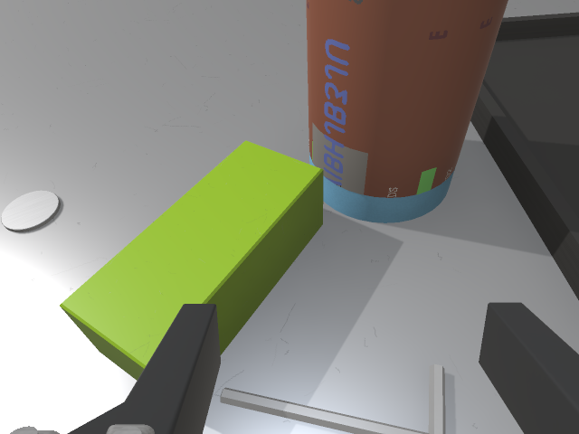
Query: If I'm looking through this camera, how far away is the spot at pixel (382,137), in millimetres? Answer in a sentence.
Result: Seen from the camera, the spot at pixel (382,137) lies at a depth of 144 mm.
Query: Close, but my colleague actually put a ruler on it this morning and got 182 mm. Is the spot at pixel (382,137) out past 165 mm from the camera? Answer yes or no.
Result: yes
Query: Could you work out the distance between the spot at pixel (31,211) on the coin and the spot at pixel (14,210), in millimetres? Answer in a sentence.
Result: As the crow flies, the spot at pixel (31,211) on the coin to the spot at pixel (14,210) is 11 mm.
